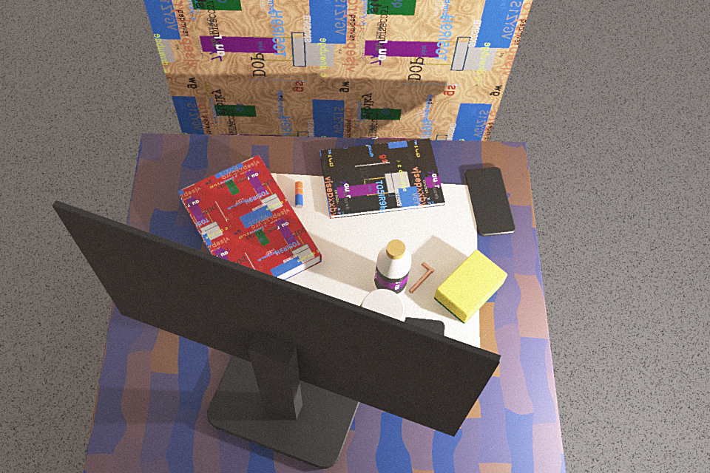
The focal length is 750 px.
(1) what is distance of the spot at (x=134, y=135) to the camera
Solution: 2.301 meters.
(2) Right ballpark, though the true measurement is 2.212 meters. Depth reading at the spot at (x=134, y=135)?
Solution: 2.212 meters.
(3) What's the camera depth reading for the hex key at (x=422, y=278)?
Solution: 1.249 meters.
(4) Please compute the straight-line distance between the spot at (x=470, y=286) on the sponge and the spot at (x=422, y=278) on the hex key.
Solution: 0.083 meters.
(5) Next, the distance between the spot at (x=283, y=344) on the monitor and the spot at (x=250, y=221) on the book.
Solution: 0.399 meters.
